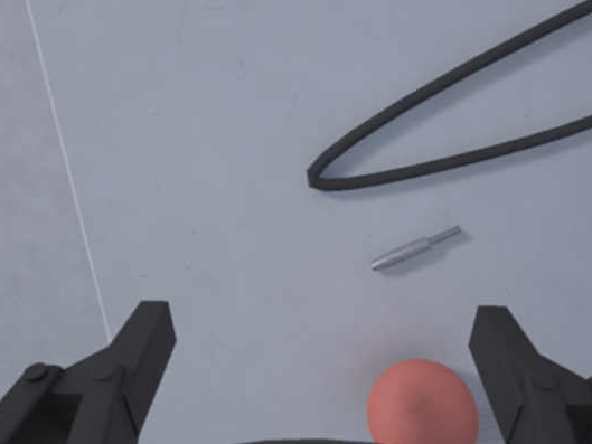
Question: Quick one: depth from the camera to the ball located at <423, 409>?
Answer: about 0.205 m

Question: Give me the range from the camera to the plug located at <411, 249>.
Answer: about 0.223 m

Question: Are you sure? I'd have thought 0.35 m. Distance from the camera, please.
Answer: about 0.223 m

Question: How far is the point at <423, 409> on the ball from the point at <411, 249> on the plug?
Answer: about 0.076 m

